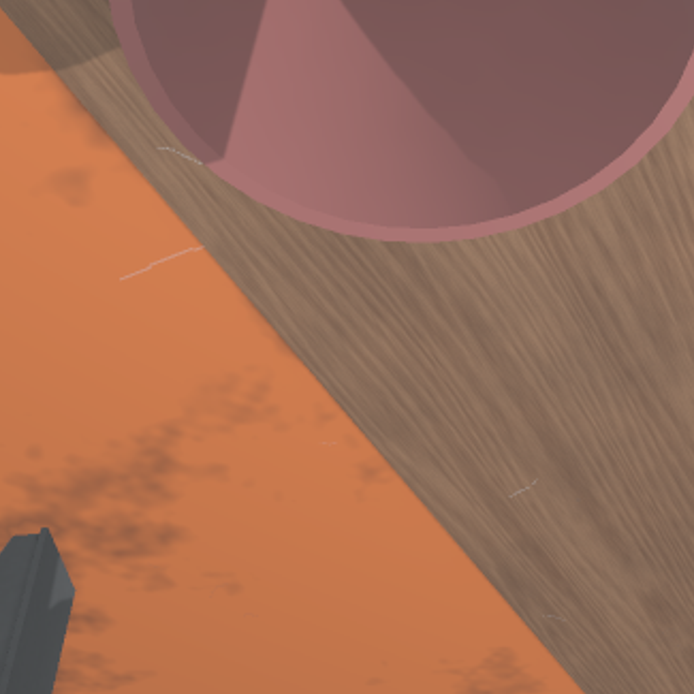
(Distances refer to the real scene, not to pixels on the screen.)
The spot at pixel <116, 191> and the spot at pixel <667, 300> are 6 inches apart.
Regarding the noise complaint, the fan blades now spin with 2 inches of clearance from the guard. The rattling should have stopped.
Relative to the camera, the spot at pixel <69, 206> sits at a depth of 12 inches.
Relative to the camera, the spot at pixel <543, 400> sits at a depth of 14 inches.
